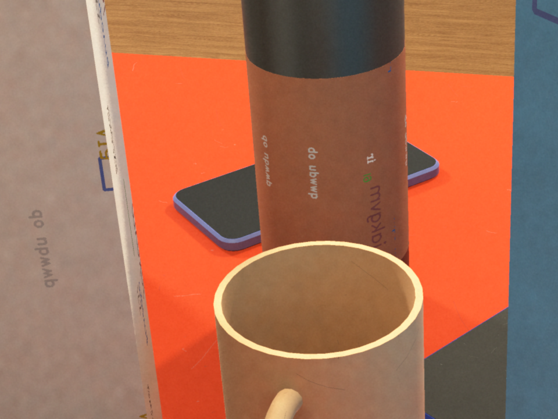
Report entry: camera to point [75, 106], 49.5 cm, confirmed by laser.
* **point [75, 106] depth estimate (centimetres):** 49.5
